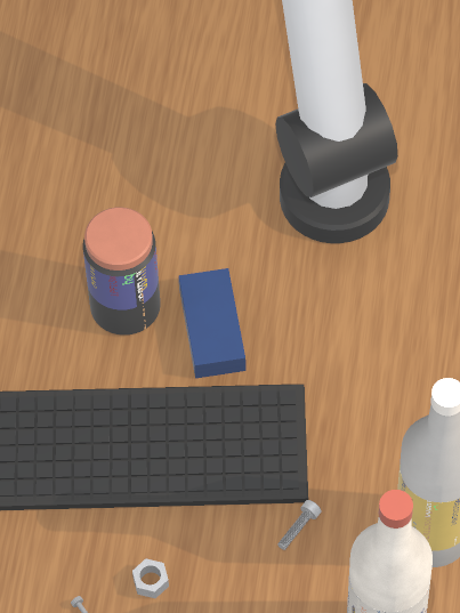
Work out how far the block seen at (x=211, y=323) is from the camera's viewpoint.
9.1 feet
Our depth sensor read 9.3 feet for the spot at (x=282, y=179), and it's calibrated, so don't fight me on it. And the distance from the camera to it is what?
9.3 feet
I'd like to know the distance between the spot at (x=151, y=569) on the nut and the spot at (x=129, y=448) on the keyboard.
0.4 feet
